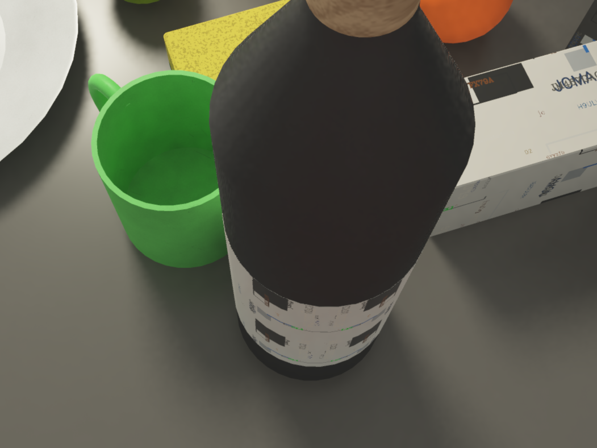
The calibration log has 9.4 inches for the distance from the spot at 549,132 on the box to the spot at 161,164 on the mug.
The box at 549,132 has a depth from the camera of 17.4 inches.
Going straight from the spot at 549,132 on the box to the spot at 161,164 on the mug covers 9.4 inches.
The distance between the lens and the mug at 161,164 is 19.9 inches.
